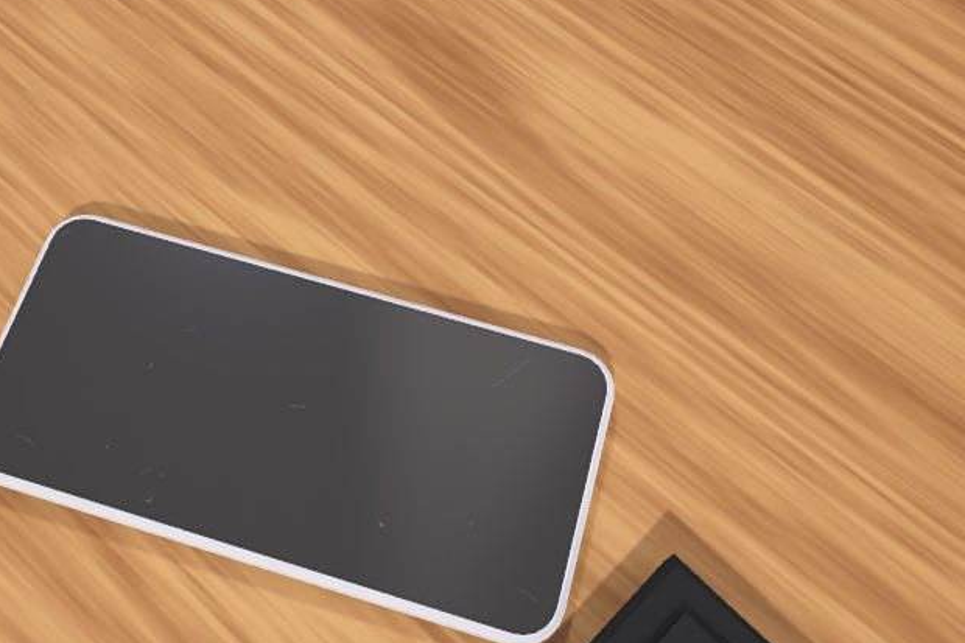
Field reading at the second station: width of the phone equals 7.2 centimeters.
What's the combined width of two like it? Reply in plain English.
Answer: That comes to 14.4 centimeters.
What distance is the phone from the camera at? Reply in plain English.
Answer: The camera sees the phone at a depth of 27 centimeters.
